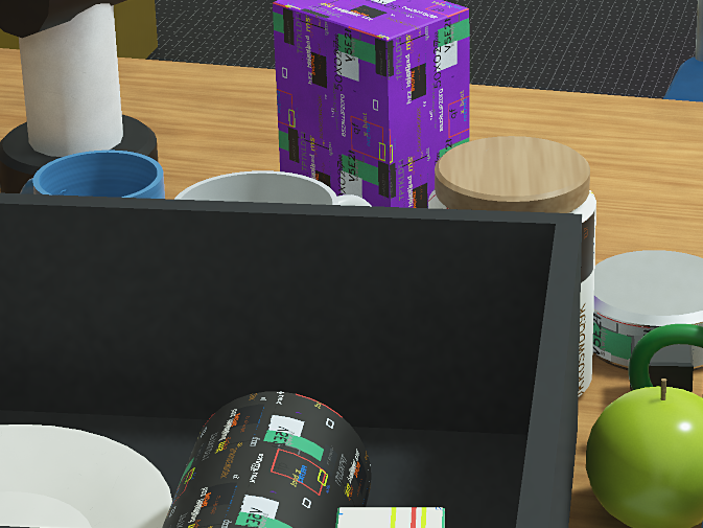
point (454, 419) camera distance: 1081 mm
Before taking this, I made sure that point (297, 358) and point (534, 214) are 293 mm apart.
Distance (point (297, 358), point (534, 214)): 293 mm
